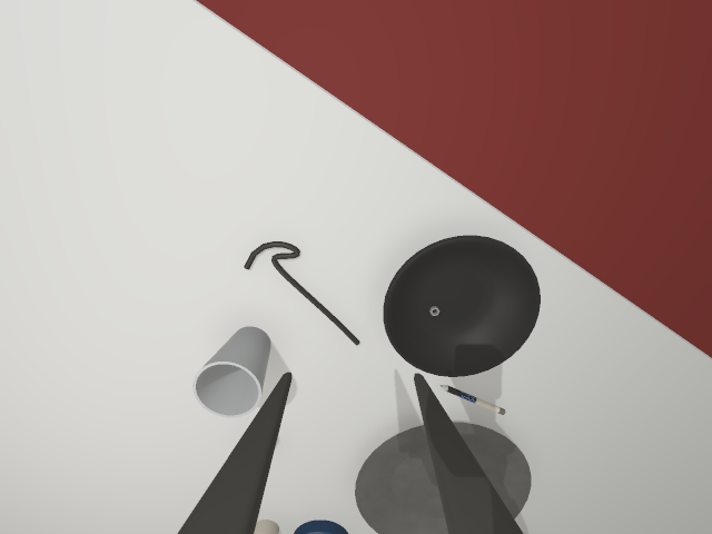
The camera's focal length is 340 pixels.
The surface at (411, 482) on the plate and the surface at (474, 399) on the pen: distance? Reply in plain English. ~16cm
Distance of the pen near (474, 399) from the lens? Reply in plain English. 44cm or so.
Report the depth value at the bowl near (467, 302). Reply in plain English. Around 40cm.
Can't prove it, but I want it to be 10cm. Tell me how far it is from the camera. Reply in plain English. That's 40cm.
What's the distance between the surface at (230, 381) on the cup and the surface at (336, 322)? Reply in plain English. Somewhere around 13cm.
